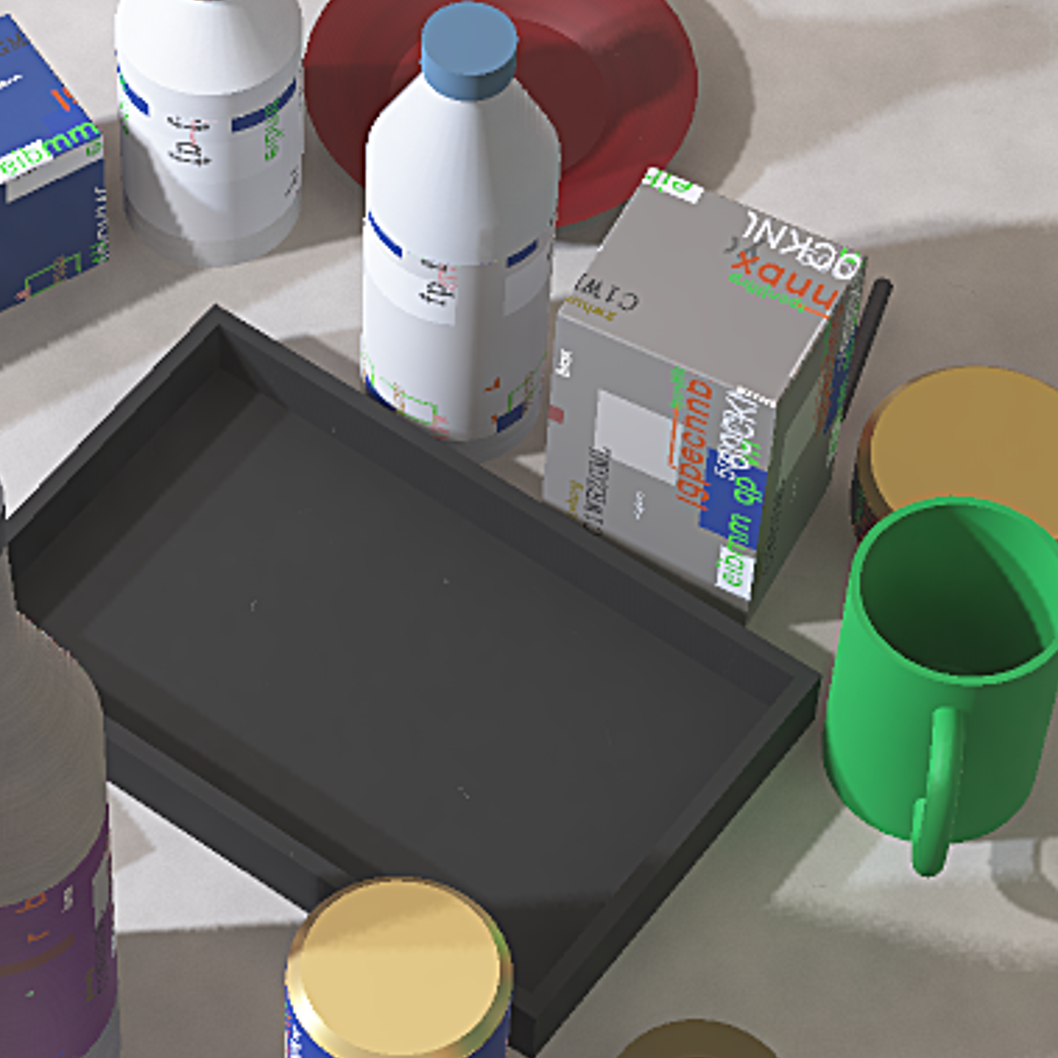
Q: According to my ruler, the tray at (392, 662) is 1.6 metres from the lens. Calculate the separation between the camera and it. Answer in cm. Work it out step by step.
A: Depth: about 160.0 cm, as given
There's nothing to calculate: the depth is 160.0 cm.
